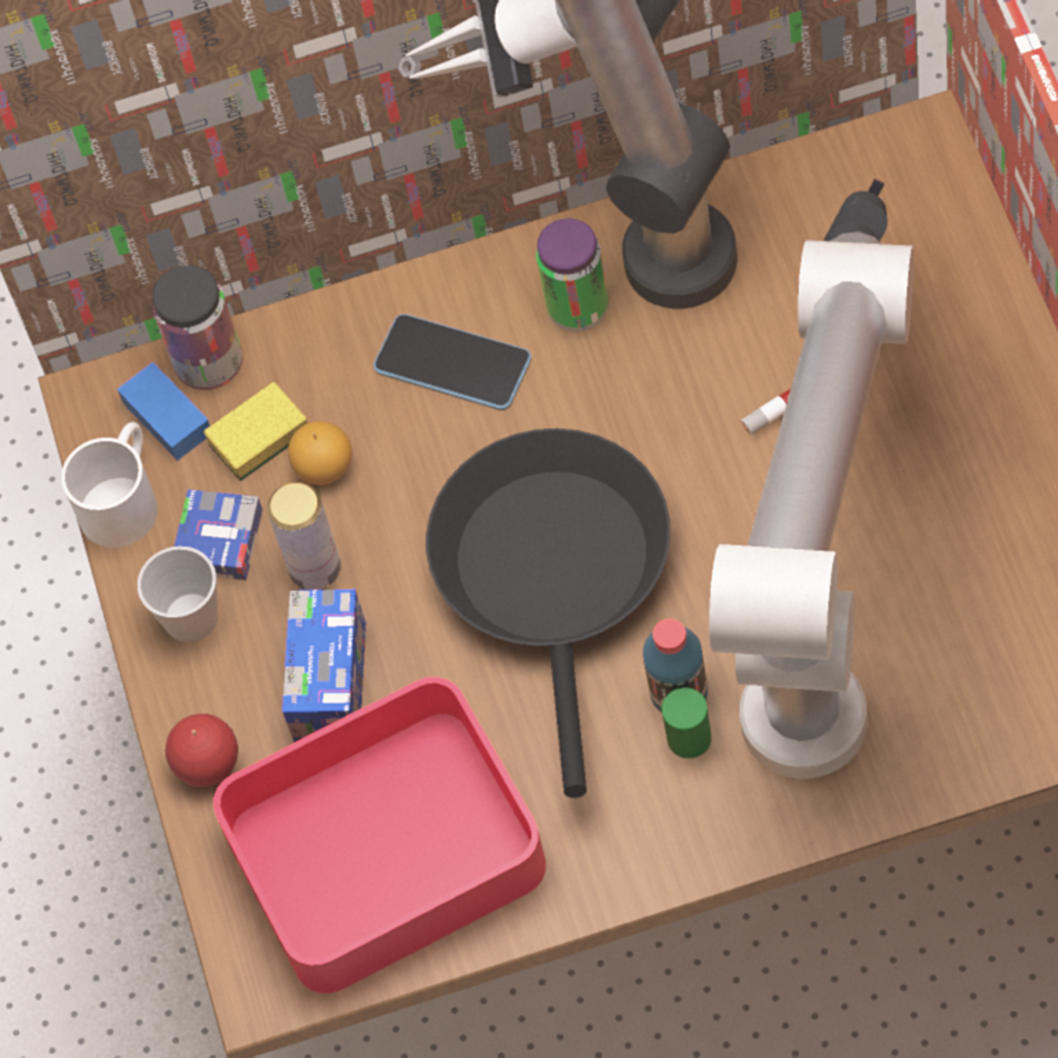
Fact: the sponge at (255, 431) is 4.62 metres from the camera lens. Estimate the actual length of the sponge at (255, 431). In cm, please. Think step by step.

Distance ≈ 462.0 cm (given)
Edge pixels: (221, 457), (294, 404)
Size in the image = √((294 - 221)² + (457 - 404)²) = 90 px
Focal length ≈ 3840 px
True size = distance × size in the image / focal length = 462.0 × 90 / 3840 = 10.8 cm
